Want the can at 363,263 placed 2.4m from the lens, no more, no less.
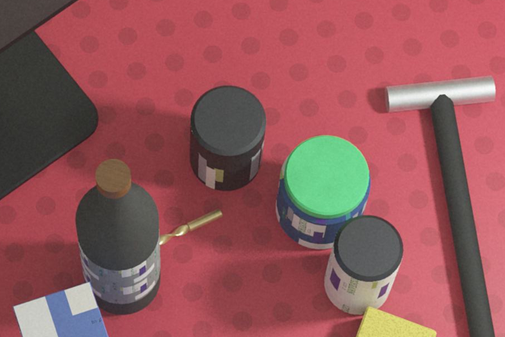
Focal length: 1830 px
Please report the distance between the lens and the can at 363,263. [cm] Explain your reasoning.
True span ≈ 6.4 cm
Opposite edges: (330, 254), (395, 275)
Span in pixels = √((395 − 330)² + (275 − 254)²) = 68 px
Depth = focal length × true span / span in pixels = 1830 × 6.4 / 68 = 172.2 cm
